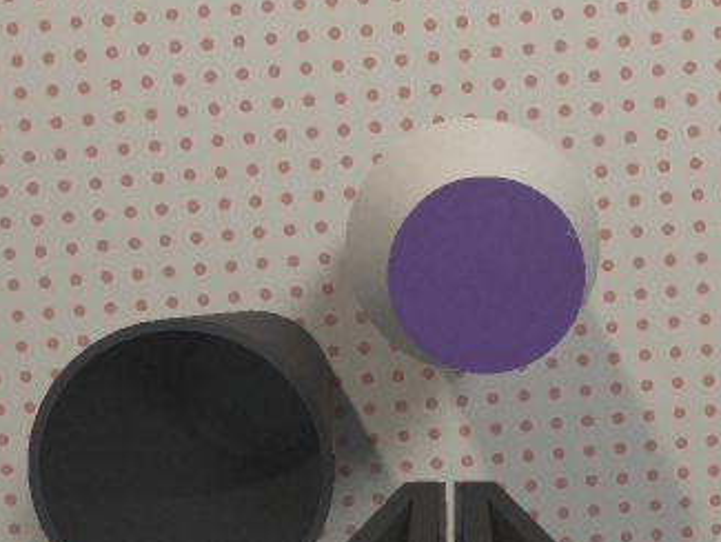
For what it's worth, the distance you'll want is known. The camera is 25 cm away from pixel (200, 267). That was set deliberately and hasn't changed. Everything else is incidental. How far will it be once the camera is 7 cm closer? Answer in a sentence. That would be 18 cm.
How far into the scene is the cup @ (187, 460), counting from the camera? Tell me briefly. Depth: 23.8 cm.
